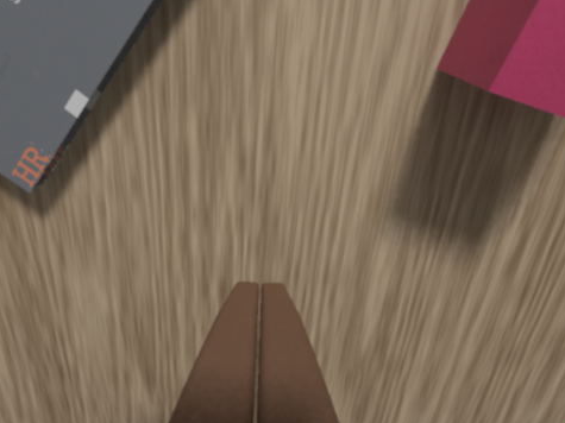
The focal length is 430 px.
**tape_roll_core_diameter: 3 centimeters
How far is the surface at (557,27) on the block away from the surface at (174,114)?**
8.5 centimeters

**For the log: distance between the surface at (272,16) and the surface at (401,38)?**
3.1 centimeters

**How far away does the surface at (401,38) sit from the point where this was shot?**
10.5 centimeters

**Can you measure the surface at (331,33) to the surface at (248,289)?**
6.5 centimeters

